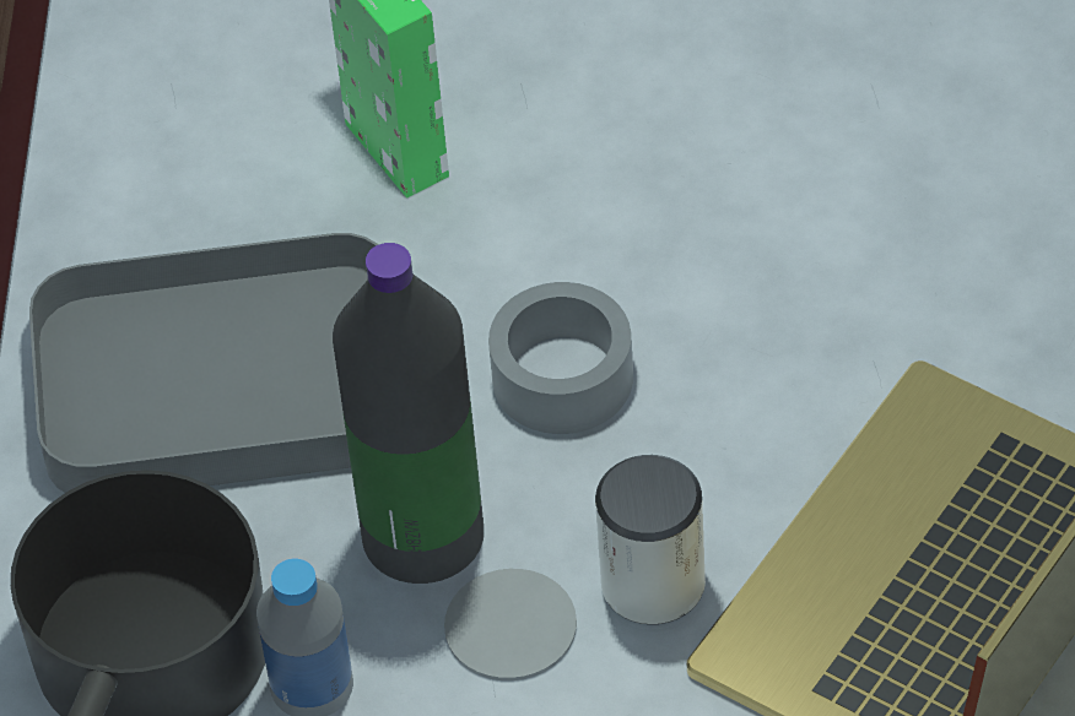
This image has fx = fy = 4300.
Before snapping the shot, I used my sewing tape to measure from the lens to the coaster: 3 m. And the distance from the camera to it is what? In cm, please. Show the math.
Distance from the camera = 300.0 cm (your figure)
So the depth is 300.0 cm.
